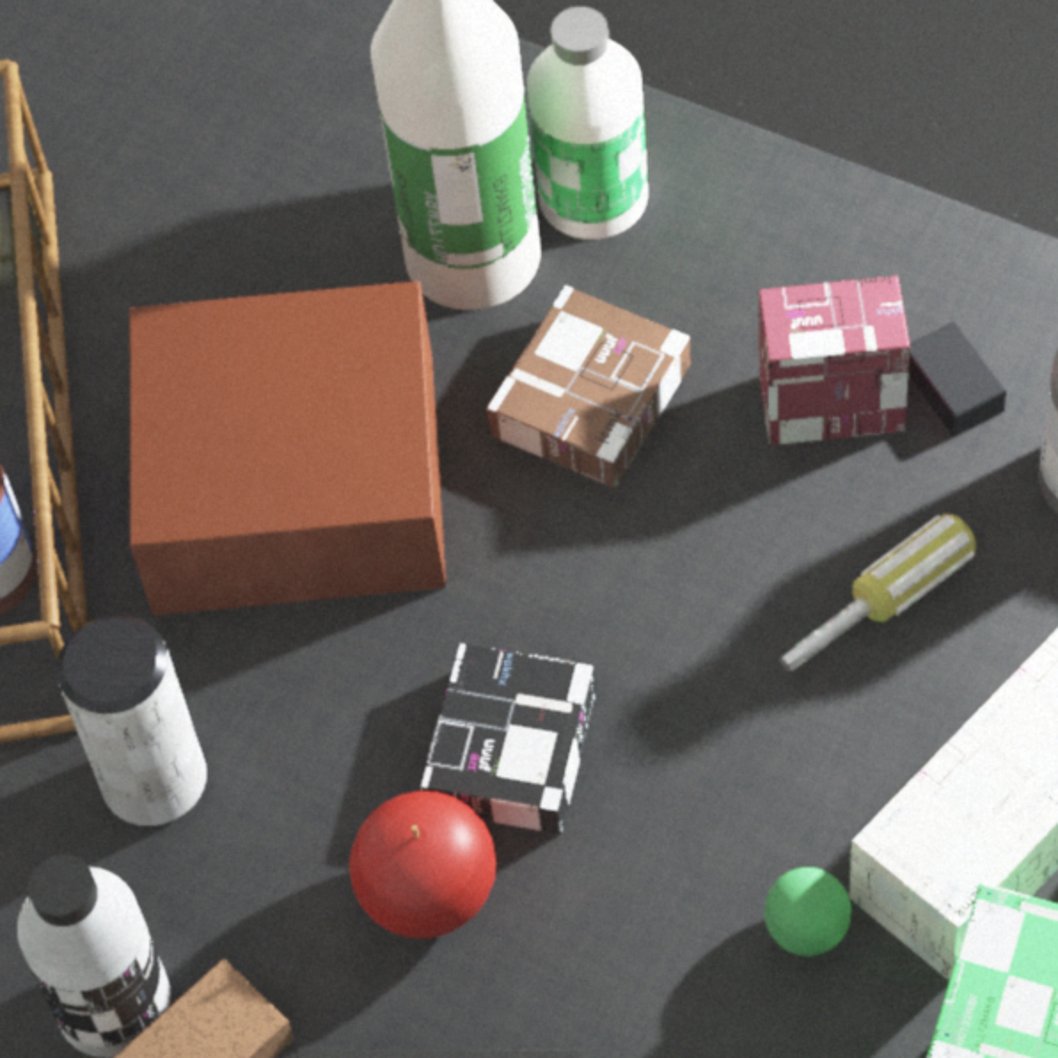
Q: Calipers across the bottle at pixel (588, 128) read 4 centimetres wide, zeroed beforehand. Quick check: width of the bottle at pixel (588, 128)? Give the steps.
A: Physical span = 4.0 cm, as given
No estimate is needed, so the answer is 4.0 cm.
